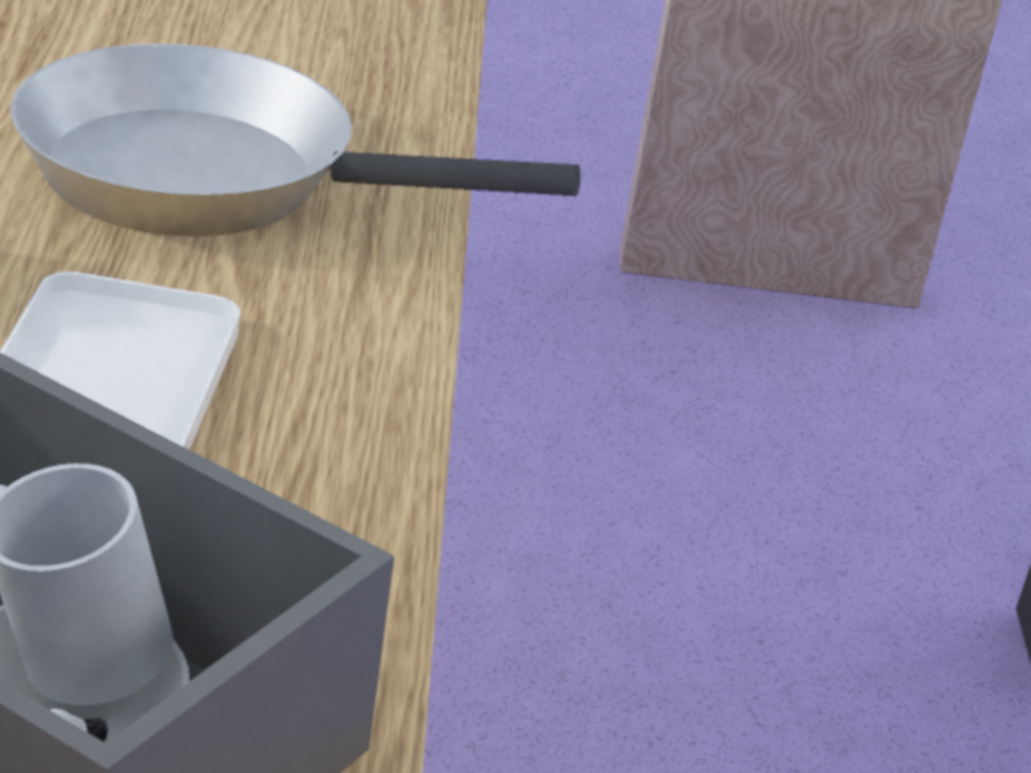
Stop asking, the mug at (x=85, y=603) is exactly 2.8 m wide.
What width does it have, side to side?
That 2.8 m doesn't fit this picture. I'd estimate 2.8 inches.
